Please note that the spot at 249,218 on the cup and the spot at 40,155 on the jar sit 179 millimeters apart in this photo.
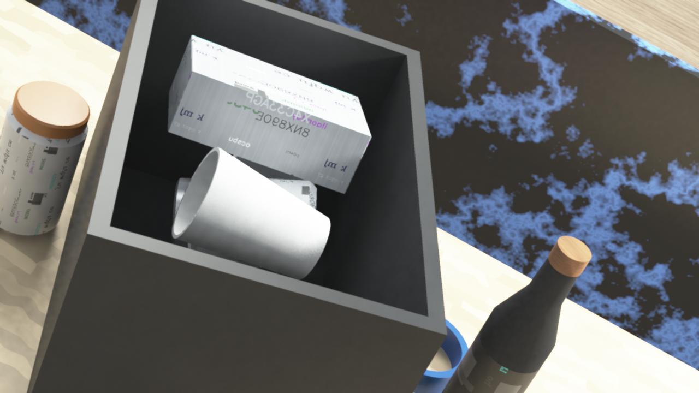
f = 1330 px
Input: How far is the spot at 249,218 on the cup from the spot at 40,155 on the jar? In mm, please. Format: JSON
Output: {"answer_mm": 179}
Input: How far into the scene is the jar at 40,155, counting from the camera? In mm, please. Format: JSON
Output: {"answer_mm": 896}
